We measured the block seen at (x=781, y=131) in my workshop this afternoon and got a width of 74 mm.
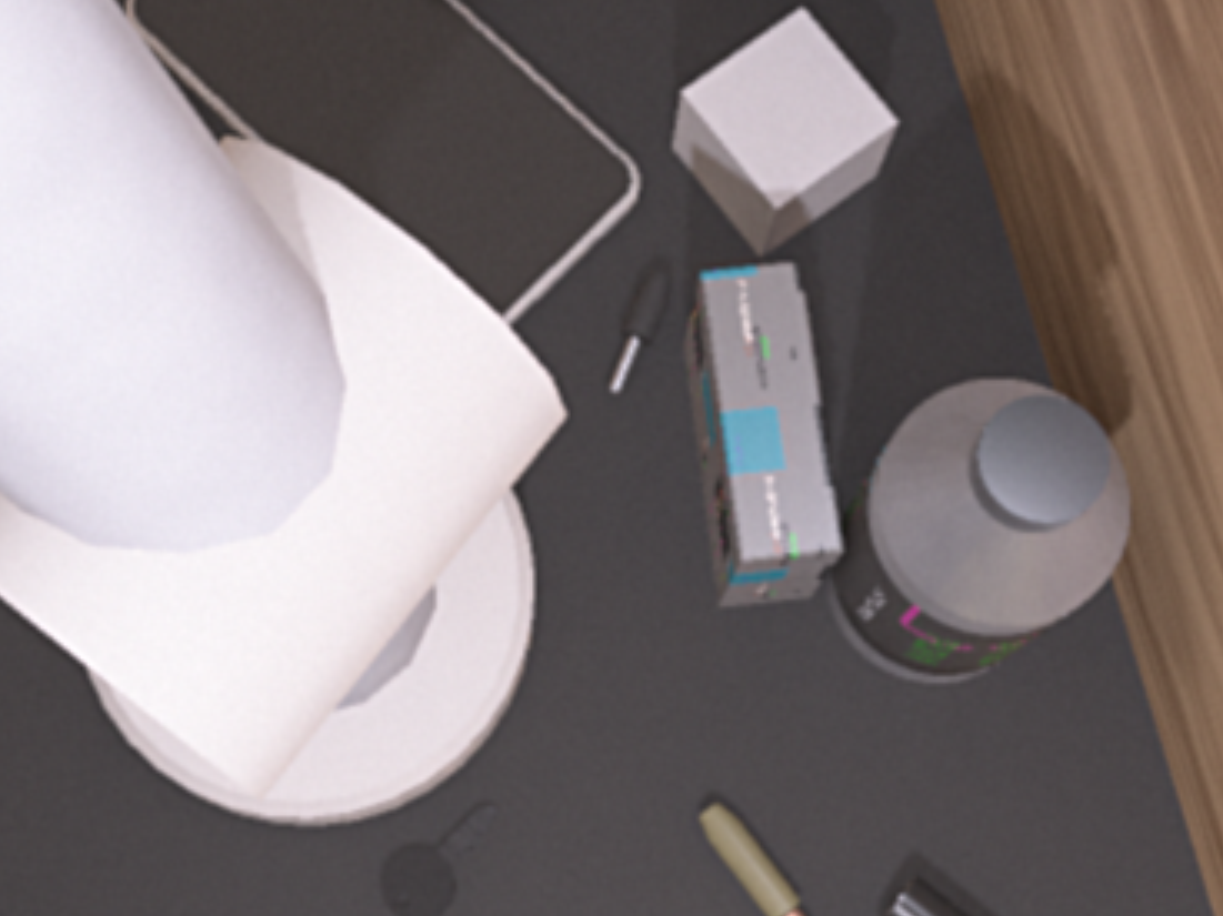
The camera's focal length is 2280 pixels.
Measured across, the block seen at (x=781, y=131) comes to 74 mm.
